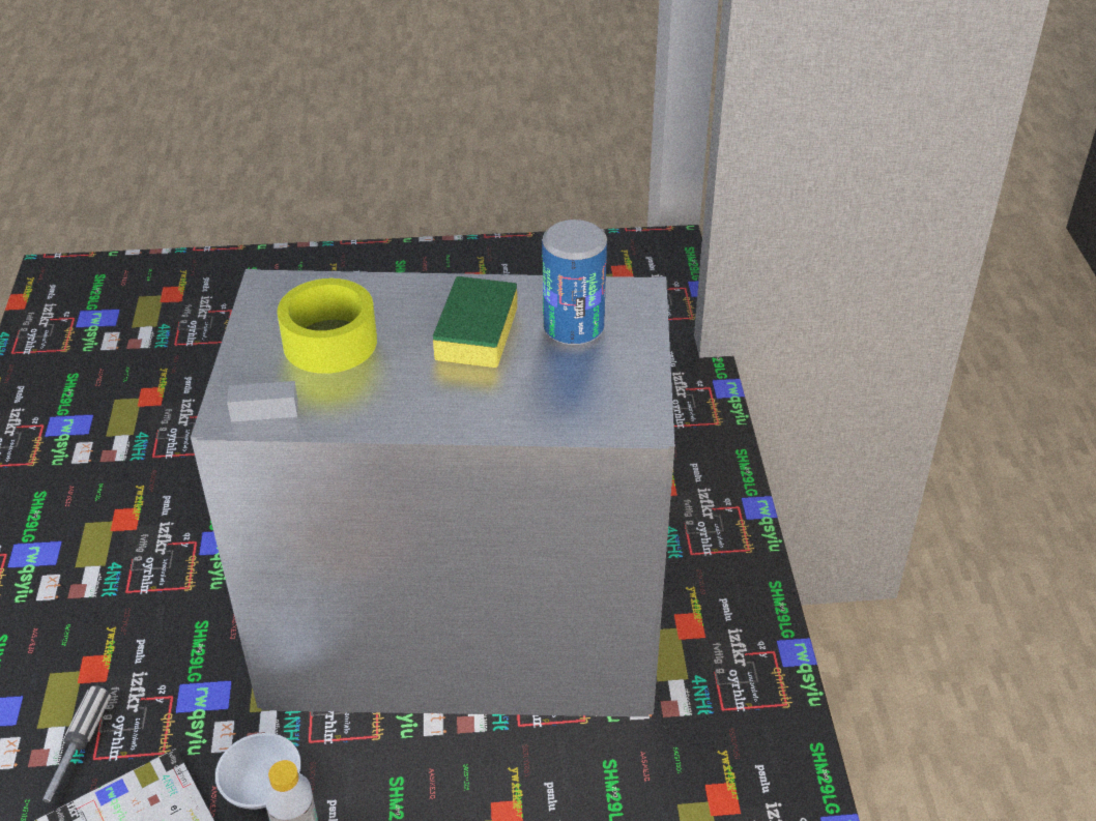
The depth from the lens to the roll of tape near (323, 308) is 4.8 ft.
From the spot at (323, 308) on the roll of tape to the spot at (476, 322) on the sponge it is 0.6 ft.
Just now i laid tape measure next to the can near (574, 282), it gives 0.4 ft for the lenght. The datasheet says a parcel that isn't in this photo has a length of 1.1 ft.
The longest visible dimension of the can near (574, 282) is 0.4 ft.
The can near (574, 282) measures 0.2 ft across.
